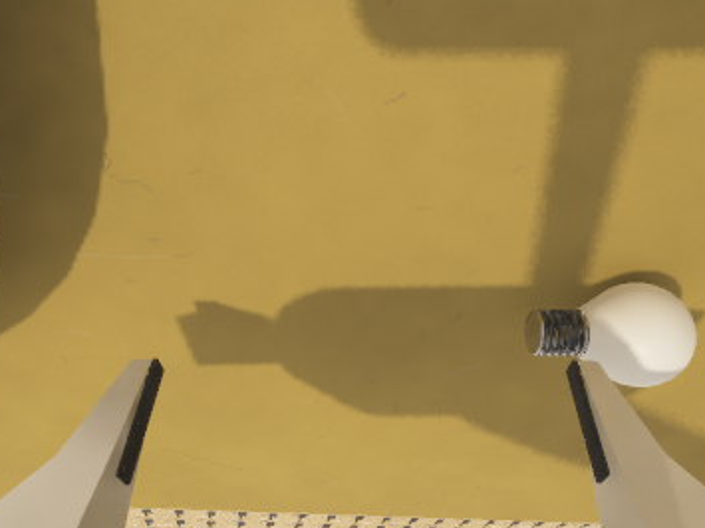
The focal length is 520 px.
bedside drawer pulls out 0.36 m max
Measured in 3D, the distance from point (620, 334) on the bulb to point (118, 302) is 0.13 m.
